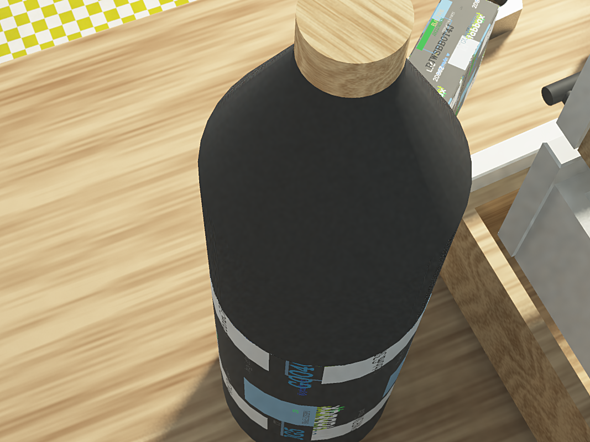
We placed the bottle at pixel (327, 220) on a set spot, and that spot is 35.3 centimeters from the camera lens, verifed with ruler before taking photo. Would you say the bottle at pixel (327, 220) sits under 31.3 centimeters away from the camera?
No.
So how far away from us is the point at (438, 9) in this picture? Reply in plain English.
Along the camera's viewing axis, the point at (438, 9) is 65.3 centimeters out.
